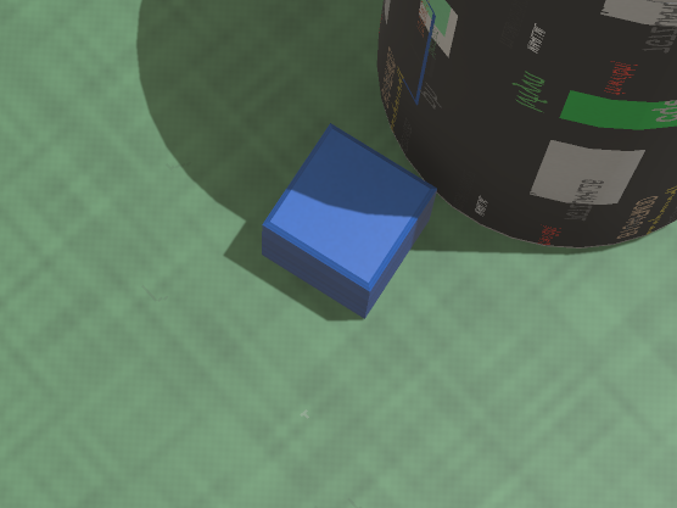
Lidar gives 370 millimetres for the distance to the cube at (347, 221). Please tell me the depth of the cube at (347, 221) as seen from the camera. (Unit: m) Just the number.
0.37

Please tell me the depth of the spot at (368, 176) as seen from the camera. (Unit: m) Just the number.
0.372

